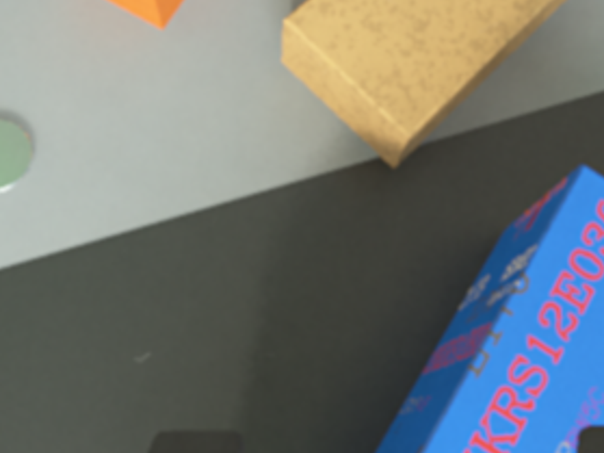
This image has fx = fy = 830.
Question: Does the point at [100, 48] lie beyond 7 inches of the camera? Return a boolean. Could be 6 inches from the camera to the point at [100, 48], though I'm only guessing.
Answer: true

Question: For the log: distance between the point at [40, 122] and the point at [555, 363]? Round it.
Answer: 7 inches

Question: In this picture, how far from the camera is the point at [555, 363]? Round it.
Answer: 8 inches

